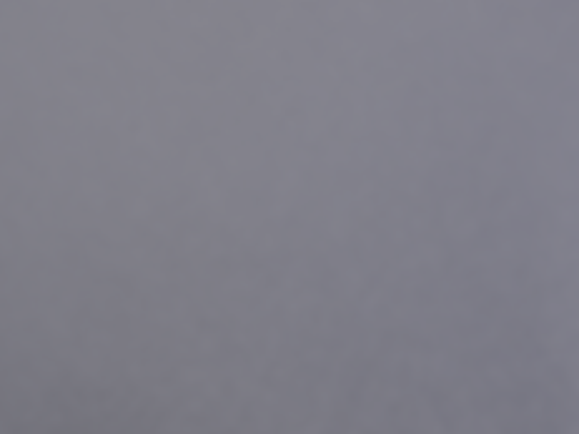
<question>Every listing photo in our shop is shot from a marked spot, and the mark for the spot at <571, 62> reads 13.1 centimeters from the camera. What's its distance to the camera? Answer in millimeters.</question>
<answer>131</answer>
